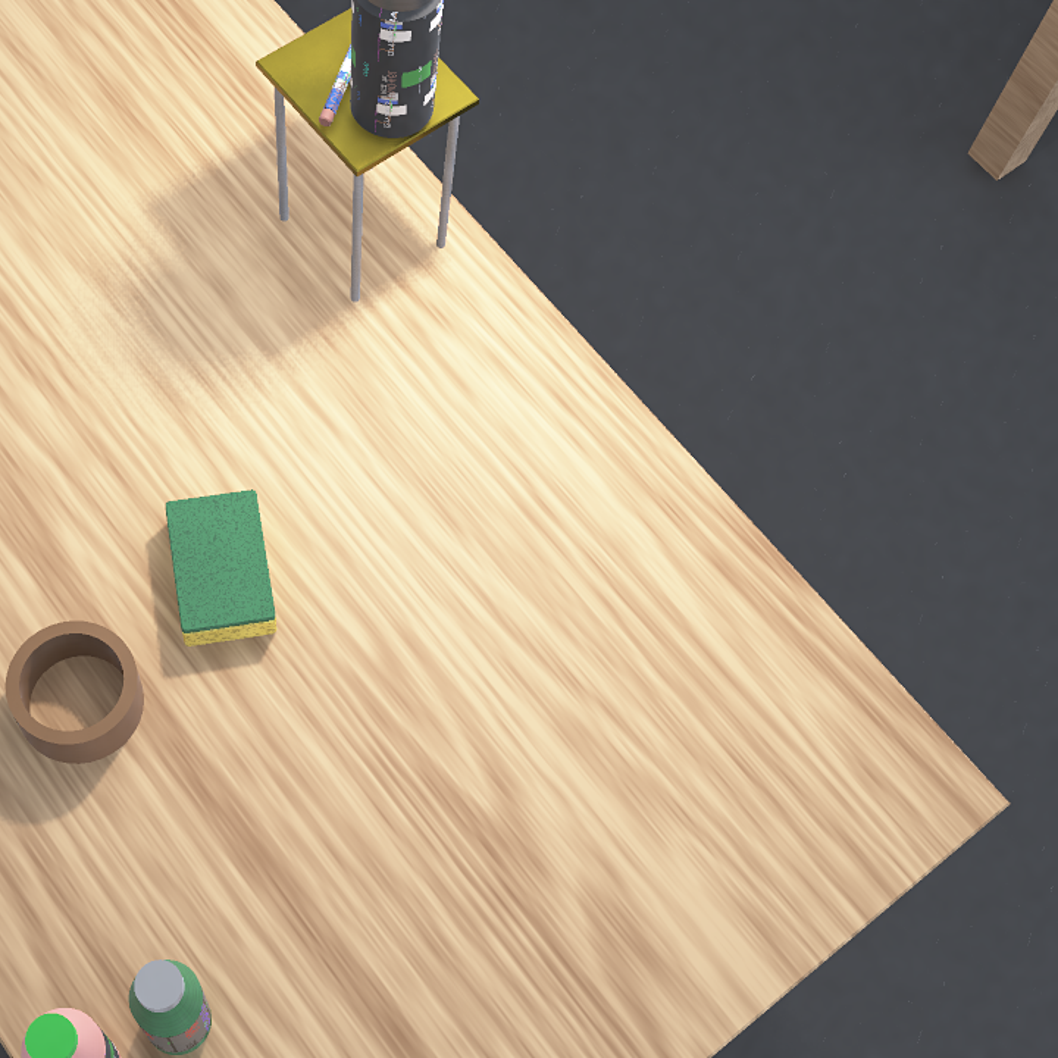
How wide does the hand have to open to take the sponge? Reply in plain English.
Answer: It's about 2.8 inches across.
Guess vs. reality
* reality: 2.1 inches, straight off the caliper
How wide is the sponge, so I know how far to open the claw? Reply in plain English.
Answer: According to the information above, 2.1 inches.
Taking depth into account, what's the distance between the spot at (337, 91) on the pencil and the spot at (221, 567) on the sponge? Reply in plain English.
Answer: Straight line: 11.1 inches.
